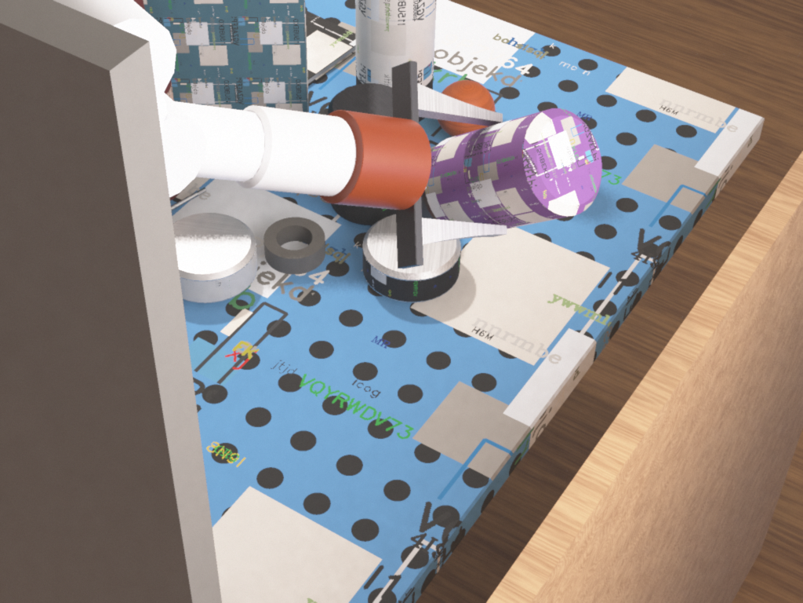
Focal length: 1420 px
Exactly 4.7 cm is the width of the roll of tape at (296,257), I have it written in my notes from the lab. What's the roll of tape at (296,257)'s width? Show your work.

Physical size ≈ 4.7 cm (your figure)
There's nothing to calculate: the width is 4.7 cm.
